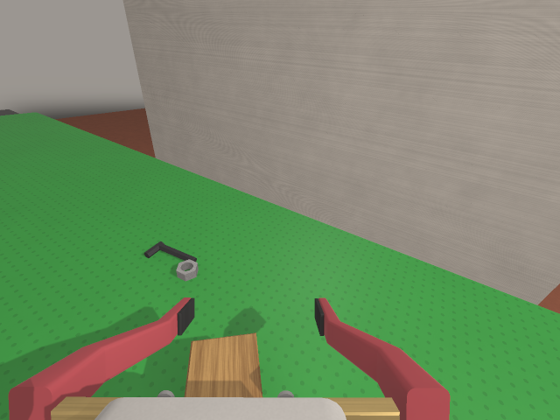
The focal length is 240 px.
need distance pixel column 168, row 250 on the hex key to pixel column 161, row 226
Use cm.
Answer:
5 centimeters
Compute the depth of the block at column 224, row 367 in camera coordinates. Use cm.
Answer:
12 centimeters
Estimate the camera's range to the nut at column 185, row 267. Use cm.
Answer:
22 centimeters
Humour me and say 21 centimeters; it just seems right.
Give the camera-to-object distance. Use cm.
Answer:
22 centimeters
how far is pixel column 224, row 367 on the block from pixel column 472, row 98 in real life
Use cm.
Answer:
53 centimeters
